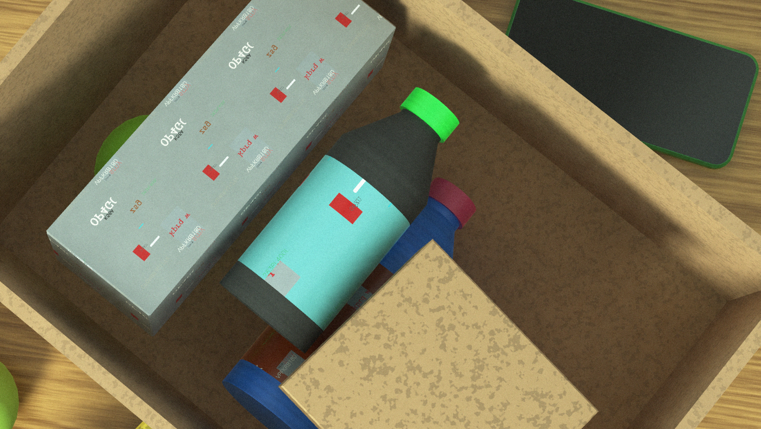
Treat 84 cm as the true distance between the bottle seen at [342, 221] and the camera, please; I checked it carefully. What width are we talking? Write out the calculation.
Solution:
Depth ≈ 84.0 cm (your figure)
Edge pixels: (308, 175), (393, 245)
Span in pixels = √((393 - 308)² + (245 - 175)²) = 110 px
Focal length ≈ 1630 px
True span = depth · span in pixels / focal length = 84.0 · 110 / 1630 = 5.7 cm
